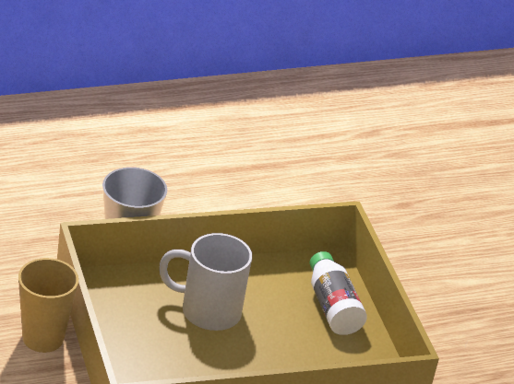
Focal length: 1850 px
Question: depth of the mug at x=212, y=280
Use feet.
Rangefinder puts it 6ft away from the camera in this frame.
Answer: 6ft

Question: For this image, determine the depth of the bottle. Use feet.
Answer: ~6ft

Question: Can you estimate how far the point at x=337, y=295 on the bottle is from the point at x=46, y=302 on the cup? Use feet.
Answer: ~1ft

